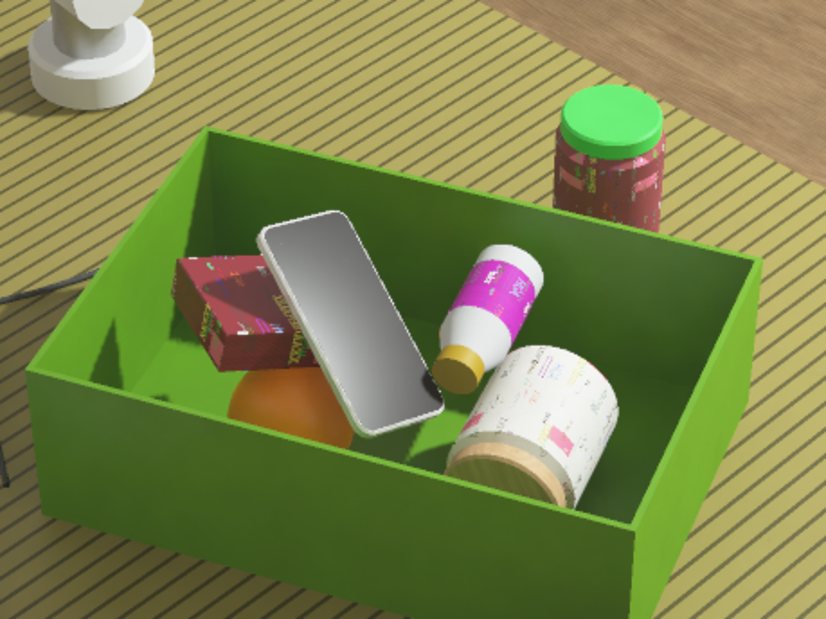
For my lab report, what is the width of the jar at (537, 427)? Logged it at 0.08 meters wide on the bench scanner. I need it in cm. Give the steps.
True span ≈ 8.0 cm, as given
Answer: 8.0 cm
